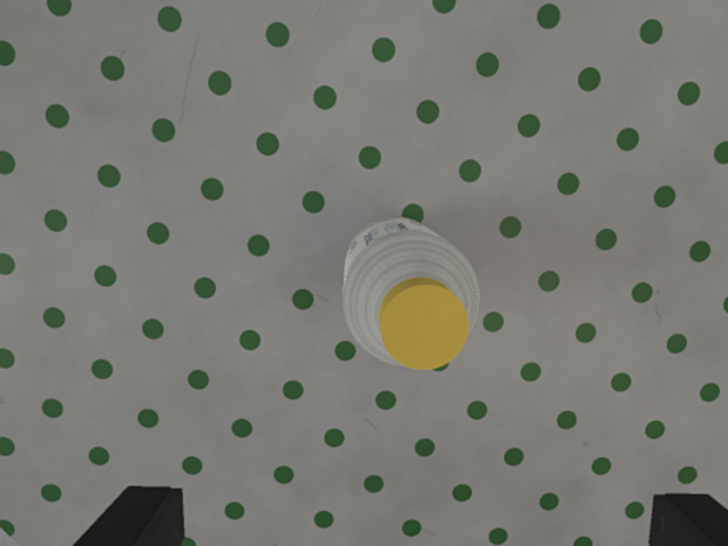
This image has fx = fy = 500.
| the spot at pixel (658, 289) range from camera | 29.6 cm |
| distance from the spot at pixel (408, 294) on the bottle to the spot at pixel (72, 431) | 25 cm |
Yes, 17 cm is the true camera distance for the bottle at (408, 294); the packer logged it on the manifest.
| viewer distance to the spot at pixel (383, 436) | 31.3 cm |
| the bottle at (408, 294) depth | 17 cm |
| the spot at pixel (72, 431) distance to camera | 30.7 cm |
